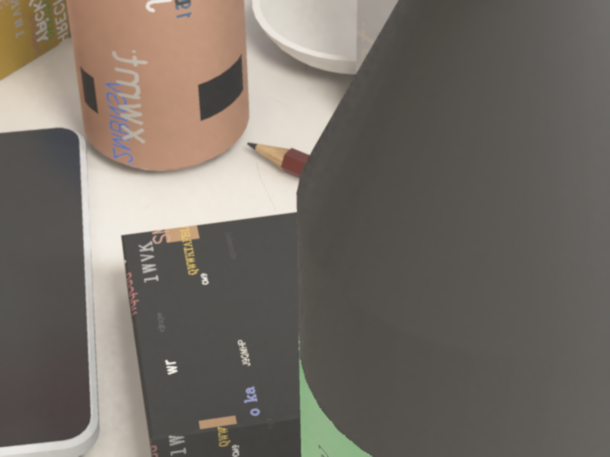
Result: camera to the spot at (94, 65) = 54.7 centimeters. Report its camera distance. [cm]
54.7 centimeters

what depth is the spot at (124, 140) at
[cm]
56.3 centimeters

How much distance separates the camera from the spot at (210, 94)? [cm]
55.4 centimeters

